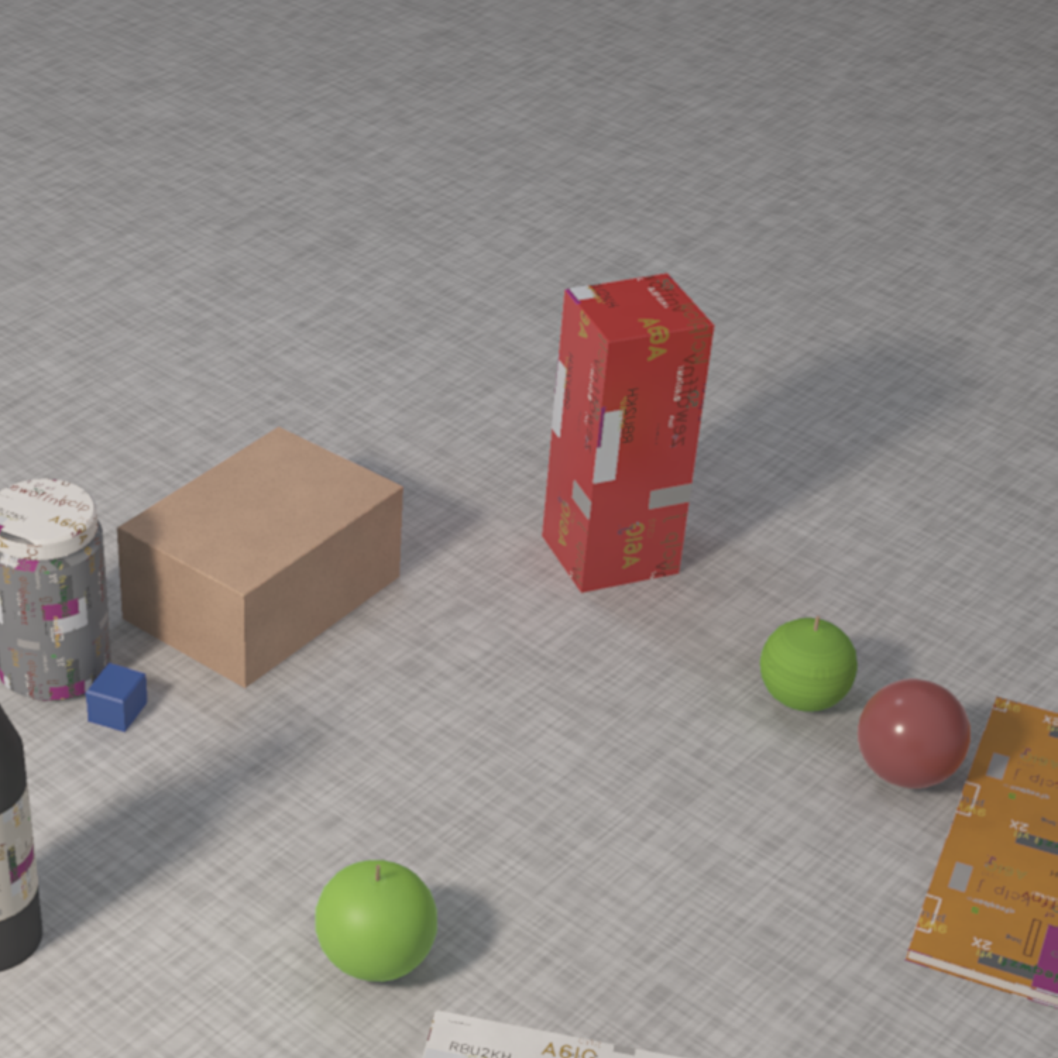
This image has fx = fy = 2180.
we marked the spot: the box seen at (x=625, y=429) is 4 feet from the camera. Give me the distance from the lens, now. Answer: 4 feet
